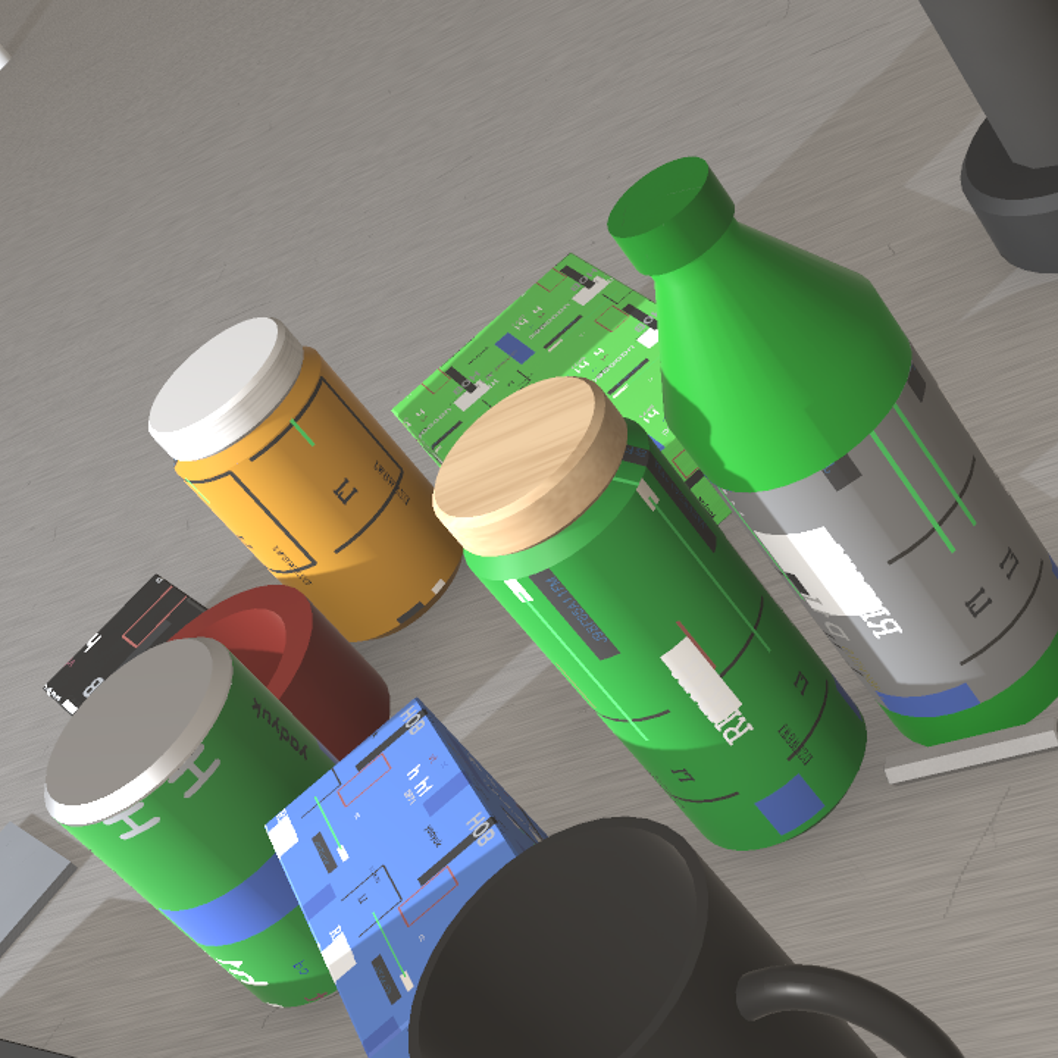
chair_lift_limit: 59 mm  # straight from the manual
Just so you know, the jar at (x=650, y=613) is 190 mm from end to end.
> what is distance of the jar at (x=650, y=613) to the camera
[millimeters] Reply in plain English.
The depth is 702 mm.
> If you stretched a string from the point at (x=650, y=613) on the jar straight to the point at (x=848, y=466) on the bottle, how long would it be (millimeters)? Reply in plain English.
It comes to 83 mm.
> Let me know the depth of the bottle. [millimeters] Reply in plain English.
The depth is 679 mm.
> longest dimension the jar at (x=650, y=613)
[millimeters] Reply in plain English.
190 mm.
